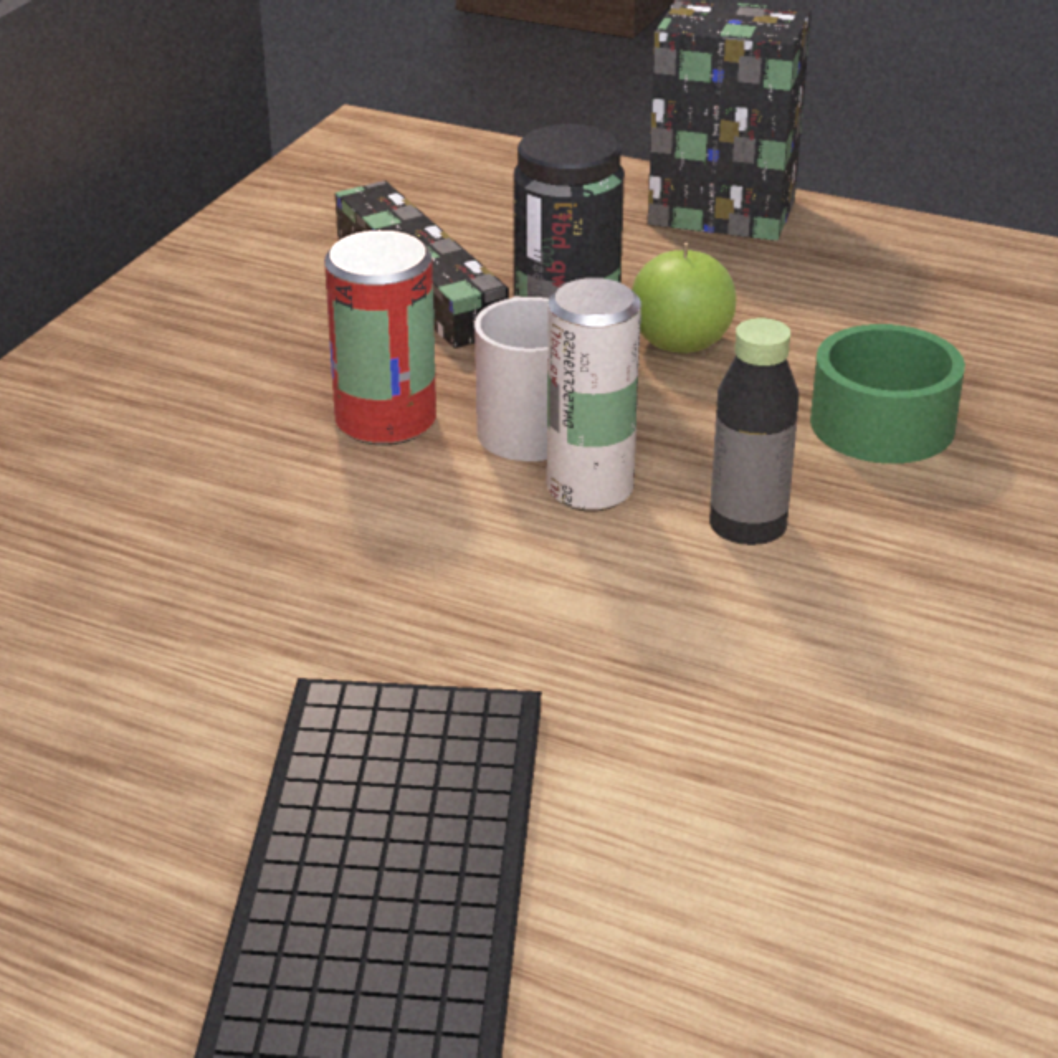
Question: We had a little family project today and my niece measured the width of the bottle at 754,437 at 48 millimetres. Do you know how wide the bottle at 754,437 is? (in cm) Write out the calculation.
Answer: True size = 4.8 cm (your figure)
Answer: 4.8 cm
